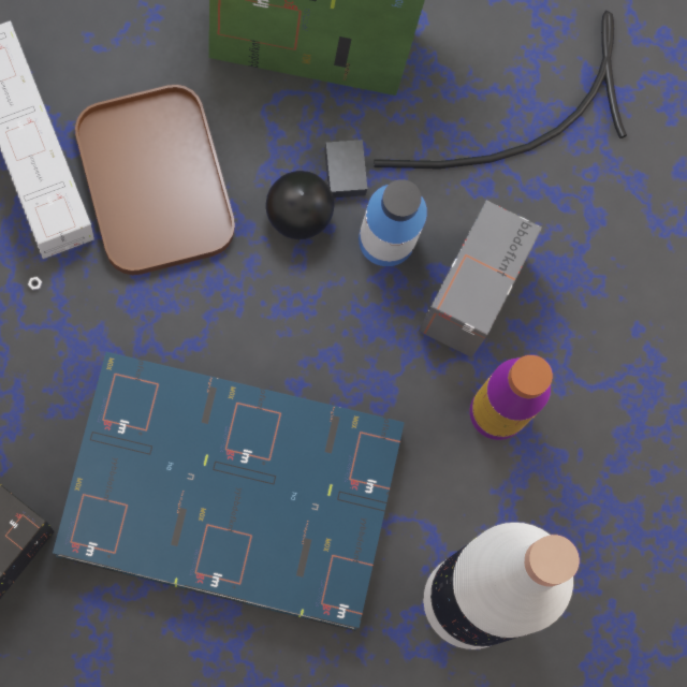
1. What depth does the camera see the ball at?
roughly 125.7 centimeters
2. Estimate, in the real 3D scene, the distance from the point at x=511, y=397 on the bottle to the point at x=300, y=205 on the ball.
roughly 23.7 centimeters
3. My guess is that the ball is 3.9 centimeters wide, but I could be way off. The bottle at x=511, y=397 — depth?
roughly 116 centimeters
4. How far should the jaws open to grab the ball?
roughly 5.5 centimeters
